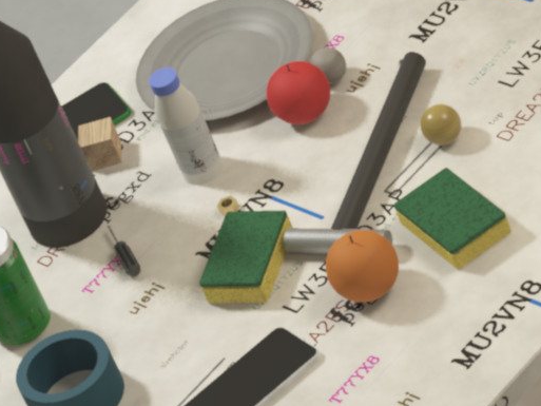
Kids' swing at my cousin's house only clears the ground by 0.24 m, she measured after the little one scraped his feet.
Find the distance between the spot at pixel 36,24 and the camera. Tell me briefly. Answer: Roughly 5.21 m.
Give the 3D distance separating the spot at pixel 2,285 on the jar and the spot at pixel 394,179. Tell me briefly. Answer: 0.42 m or so.
